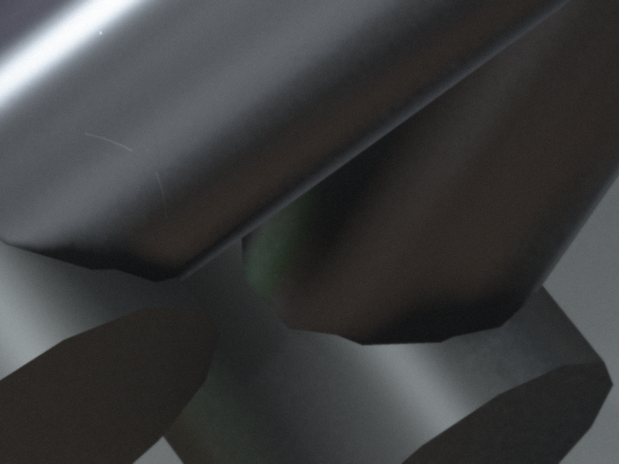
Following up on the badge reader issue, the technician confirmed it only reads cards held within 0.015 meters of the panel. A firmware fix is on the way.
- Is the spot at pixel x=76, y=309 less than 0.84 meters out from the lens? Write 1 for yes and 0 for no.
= 1
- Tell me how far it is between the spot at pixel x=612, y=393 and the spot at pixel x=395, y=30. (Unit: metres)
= 0.32
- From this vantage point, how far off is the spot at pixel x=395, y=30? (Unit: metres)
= 0.66
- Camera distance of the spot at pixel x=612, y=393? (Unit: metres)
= 0.97
